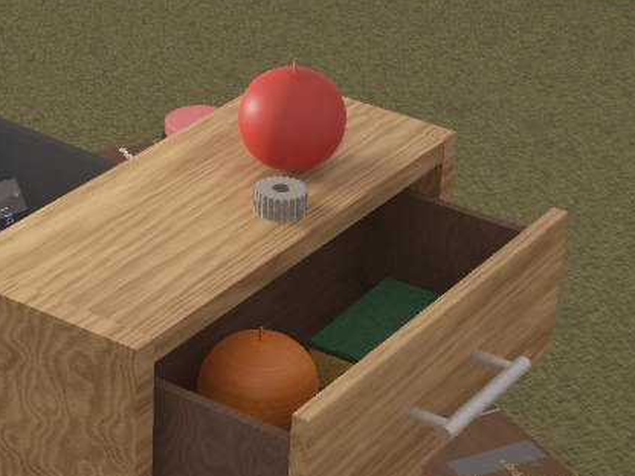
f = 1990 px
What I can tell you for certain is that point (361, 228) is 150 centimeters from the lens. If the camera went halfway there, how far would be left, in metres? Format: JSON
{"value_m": 0.75}
